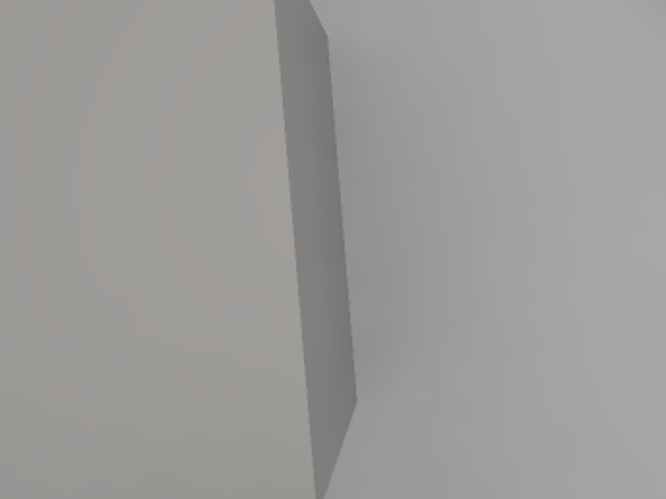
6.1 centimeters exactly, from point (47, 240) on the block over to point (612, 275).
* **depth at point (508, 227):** 10 centimeters
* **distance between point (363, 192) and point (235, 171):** 4.1 centimeters
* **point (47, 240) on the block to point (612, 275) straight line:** 6.1 centimeters
